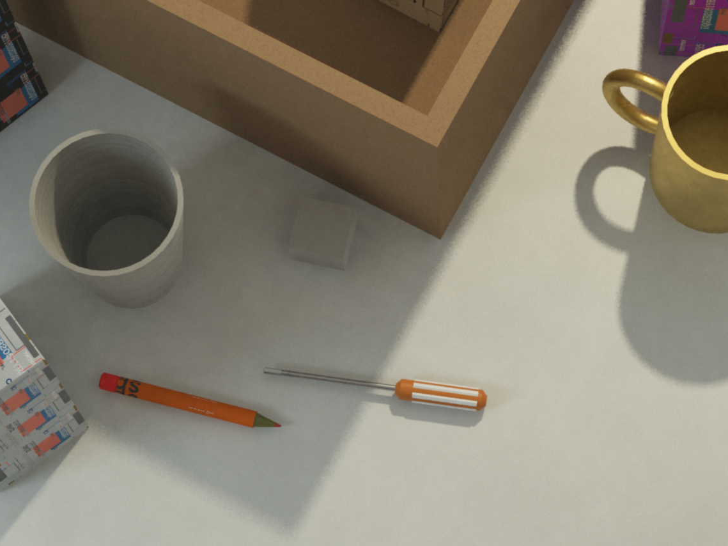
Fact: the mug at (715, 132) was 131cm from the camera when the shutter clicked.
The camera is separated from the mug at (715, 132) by 131cm.
